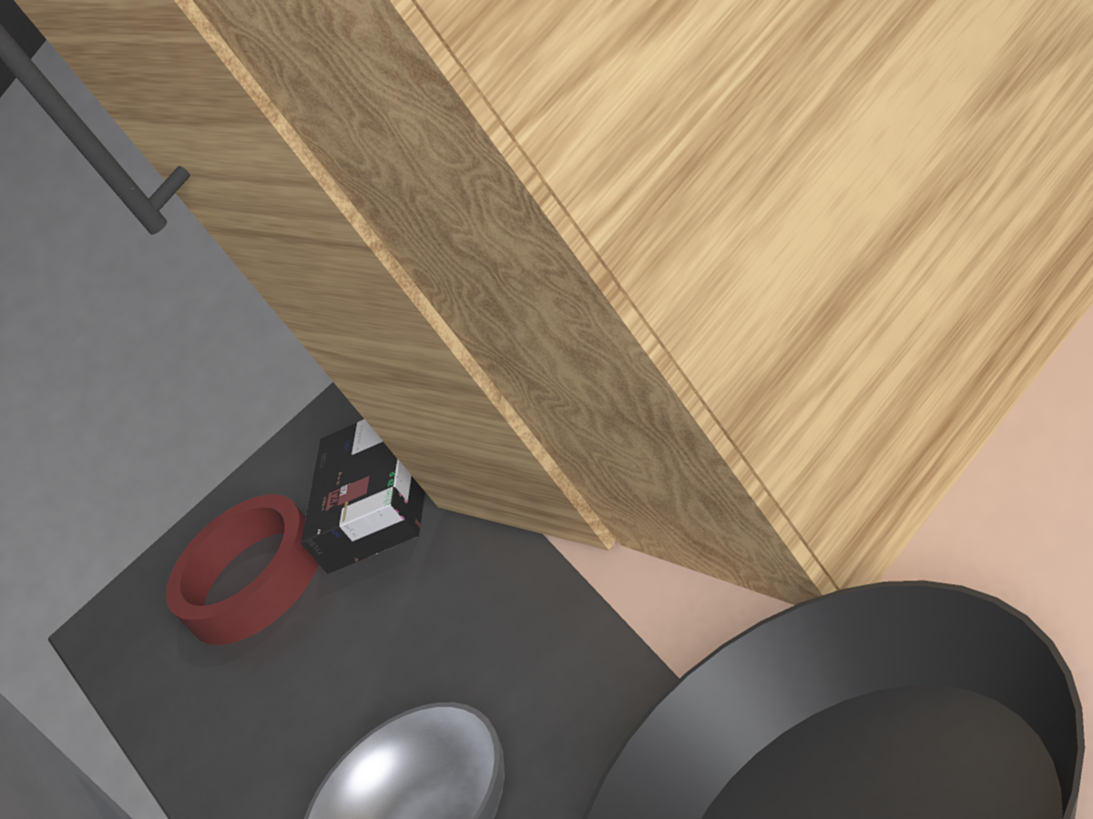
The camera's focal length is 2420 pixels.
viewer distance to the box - 4.6 feet
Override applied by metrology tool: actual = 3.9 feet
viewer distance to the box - 3.9 feet
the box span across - 0.2 feet
